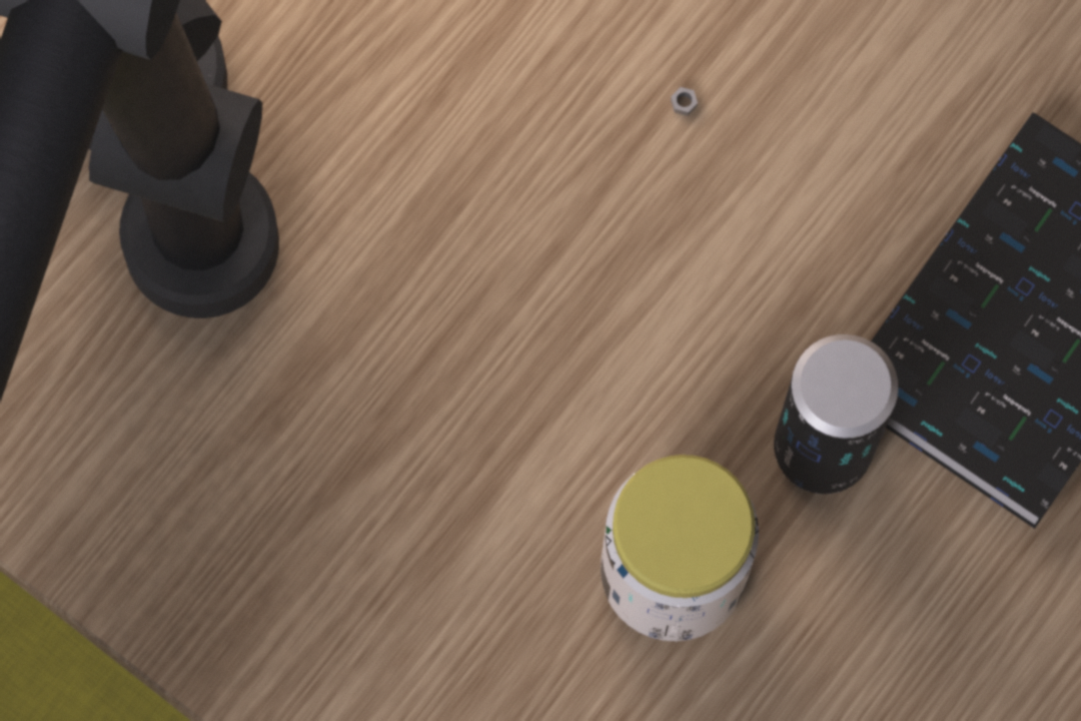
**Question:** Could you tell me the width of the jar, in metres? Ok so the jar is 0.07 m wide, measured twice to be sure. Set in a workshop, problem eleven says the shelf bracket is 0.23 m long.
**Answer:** 0.07 m

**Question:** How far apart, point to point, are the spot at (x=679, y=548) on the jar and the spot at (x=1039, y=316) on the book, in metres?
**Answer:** roughly 0.25 m

